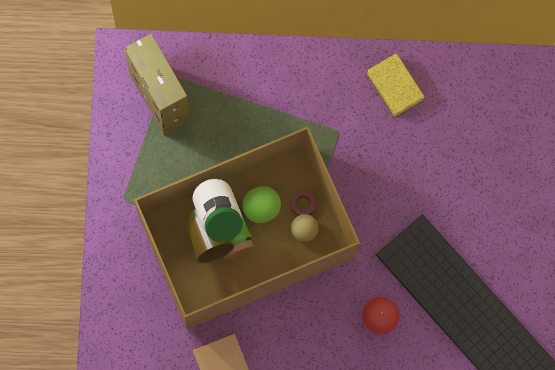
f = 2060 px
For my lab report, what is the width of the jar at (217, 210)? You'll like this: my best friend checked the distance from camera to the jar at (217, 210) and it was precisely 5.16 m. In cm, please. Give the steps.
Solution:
Distance from the camera = 516.0 cm, as given
Opposite edges: (199, 217), (236, 202)
Size in pixels = √((236 − 199)² + (217 − 202)²) = 40 px
Real size = distance from the camera × size in pixels ÷ focal length = 516.0 × 40 ÷ 2060 = 10.0 cm
